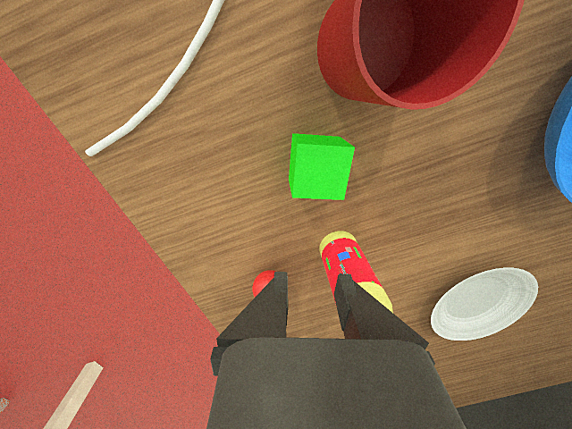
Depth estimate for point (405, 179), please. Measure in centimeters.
26
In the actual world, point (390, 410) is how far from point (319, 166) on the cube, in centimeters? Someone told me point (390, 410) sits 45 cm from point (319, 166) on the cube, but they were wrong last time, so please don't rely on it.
16.1
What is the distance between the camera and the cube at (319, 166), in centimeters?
19.8
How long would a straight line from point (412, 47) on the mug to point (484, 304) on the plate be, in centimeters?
37.4
